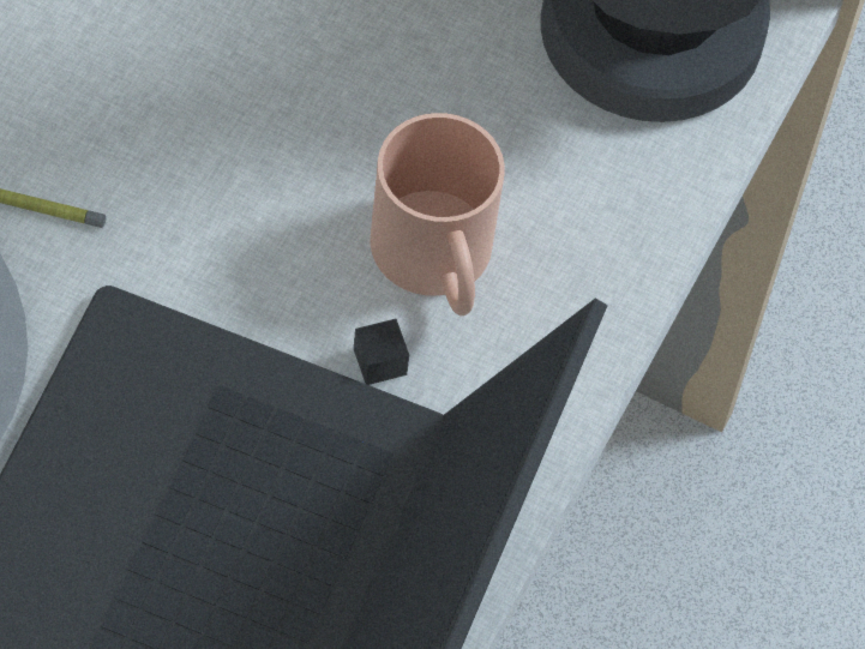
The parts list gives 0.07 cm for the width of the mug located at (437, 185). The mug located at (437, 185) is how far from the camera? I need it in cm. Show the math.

0.07 cm can't be right, so I'll go by the picture.
Real size ≈ 7.2 cm
Opposite edges: (374, 201), (495, 221)
Size in pixels = √((495 - 374)² + (221 - 201)²) = 123 px
Focal length ≈ 3200 px
Depth = focal length · real size / size in pixels = 3200 · 7.2 / 123 = 187.3 cm
